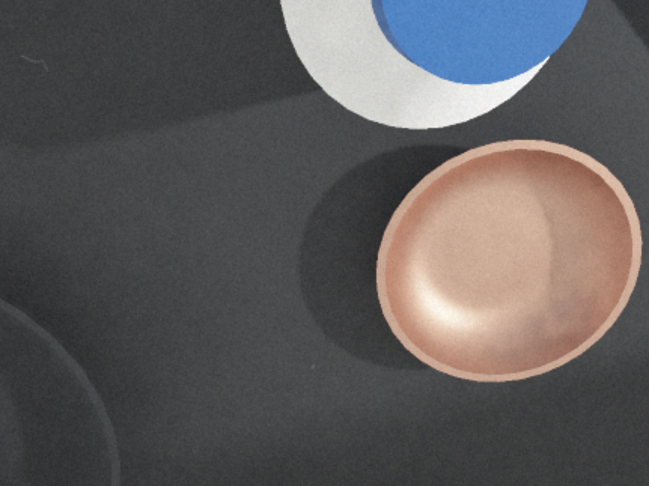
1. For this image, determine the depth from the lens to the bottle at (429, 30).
It's about 96 mm away.
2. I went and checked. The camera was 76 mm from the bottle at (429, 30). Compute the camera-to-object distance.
It's 76 mm away.
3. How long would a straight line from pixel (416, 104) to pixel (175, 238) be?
I get 107 mm.
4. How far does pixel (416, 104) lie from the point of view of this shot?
It's 102 mm away.
